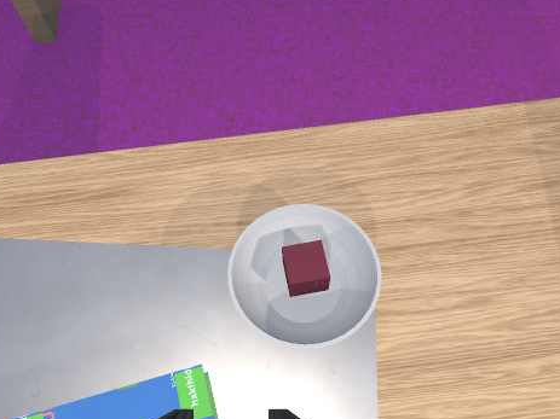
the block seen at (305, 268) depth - 39.7 cm
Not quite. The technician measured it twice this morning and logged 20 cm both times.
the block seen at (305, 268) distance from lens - 20 cm
